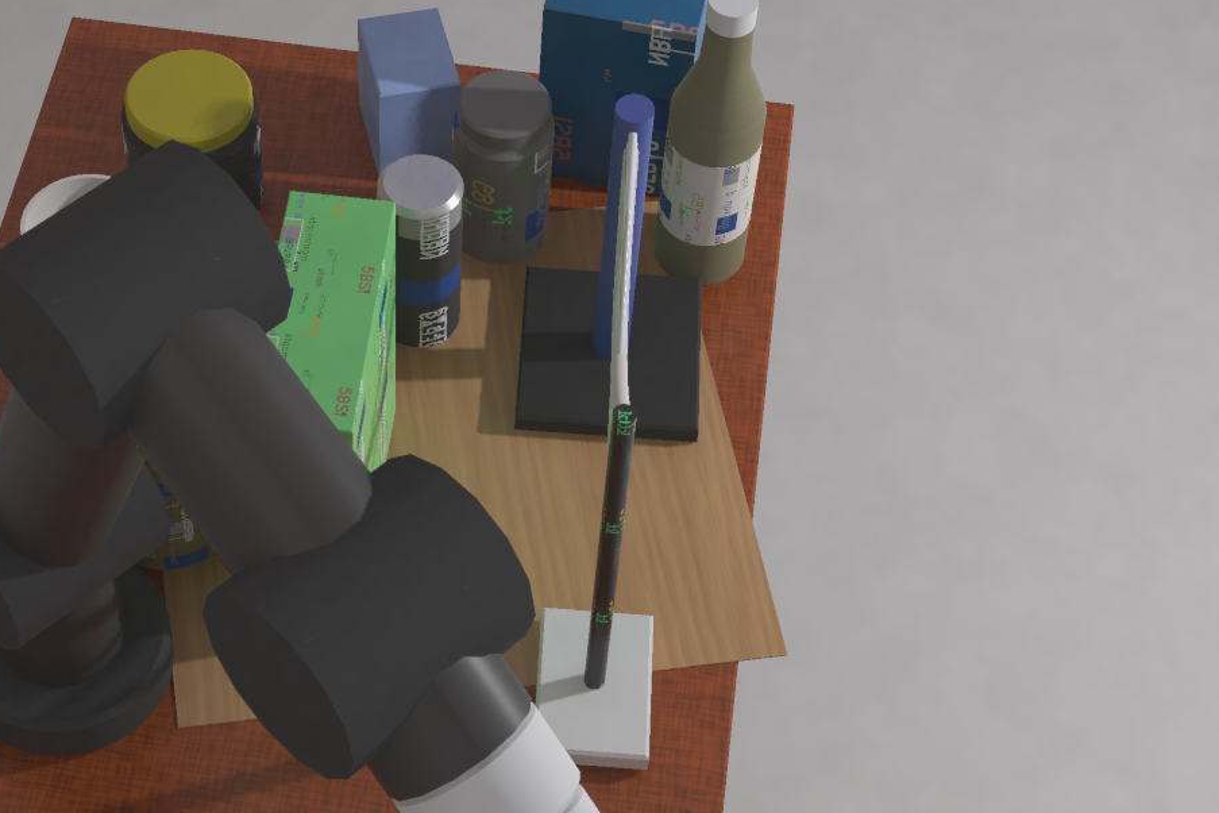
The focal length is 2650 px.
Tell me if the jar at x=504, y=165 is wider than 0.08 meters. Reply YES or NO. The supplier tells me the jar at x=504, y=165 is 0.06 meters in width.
NO
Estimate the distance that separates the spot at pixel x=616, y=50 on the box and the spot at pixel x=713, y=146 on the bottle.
0.1 meters
